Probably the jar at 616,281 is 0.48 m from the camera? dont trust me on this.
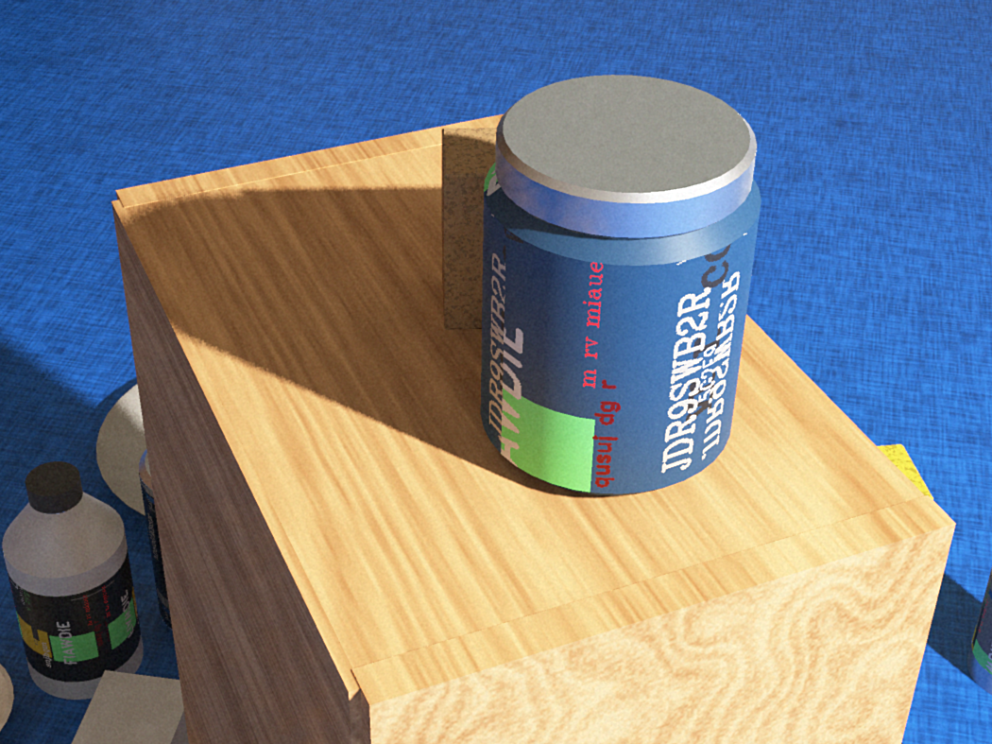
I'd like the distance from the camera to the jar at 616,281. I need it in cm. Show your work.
True size ~ 7.9 cm
Edge pixels: (483, 267), (747, 302)
Size in the image = sqrt((747 - 483)**2 + (302 - 267)**2) = 266 px
Focal length ~ 1630 px
Depth = focal length * true size / size in the image = 1630 * 7.9 / 266 = 48.4 cm
